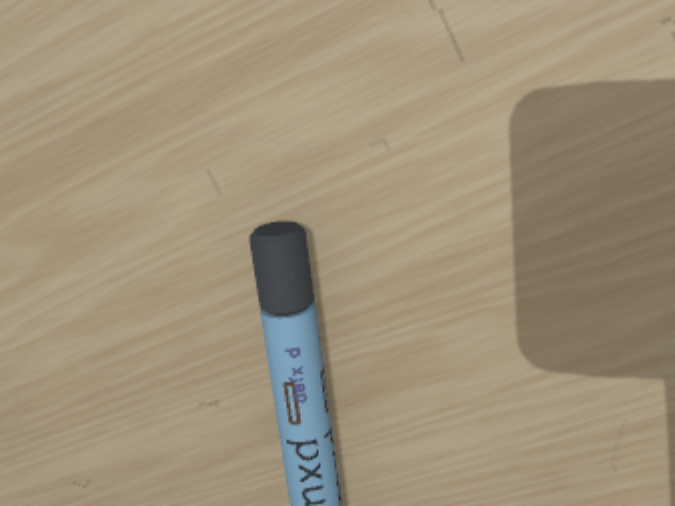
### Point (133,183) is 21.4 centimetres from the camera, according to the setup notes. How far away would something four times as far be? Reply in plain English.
That comes to 85.6 centimetres.

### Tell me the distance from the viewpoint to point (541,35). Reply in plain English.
The camera is 18.1 centimetres from point (541,35).

